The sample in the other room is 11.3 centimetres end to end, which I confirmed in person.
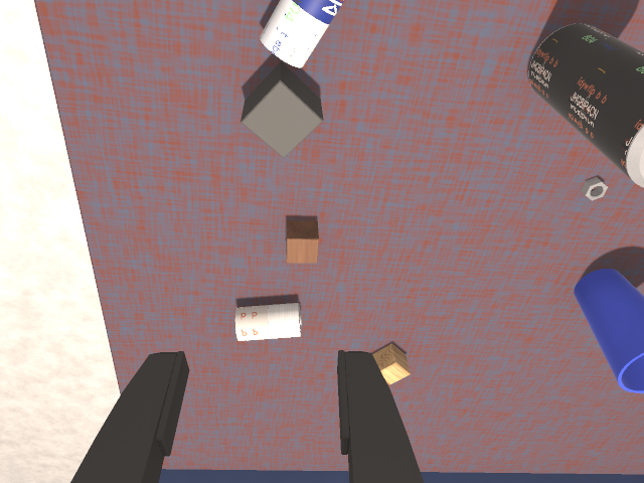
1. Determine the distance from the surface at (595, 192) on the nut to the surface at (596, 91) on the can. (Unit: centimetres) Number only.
16.9
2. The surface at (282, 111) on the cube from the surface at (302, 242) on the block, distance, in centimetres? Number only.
12
